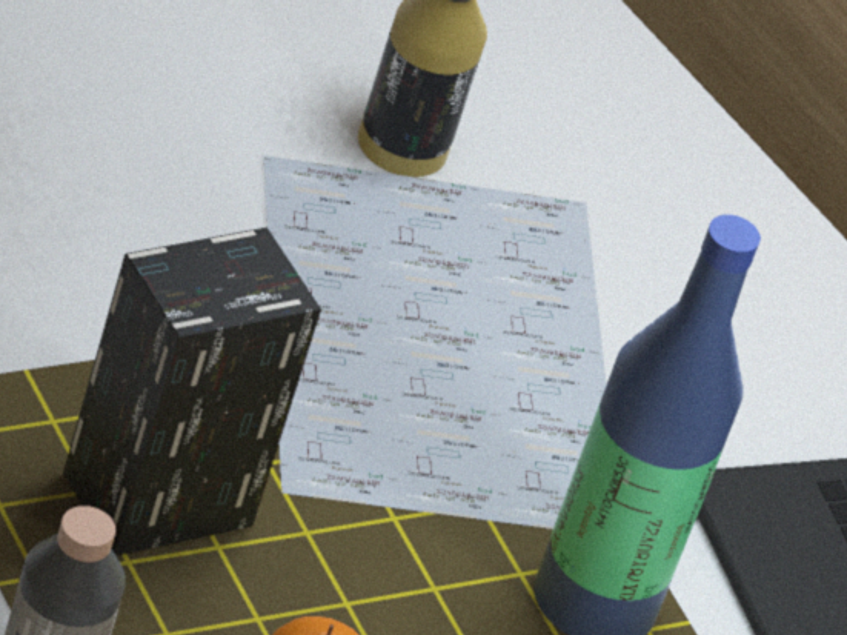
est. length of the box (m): 0.2
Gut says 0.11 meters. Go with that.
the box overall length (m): 0.2
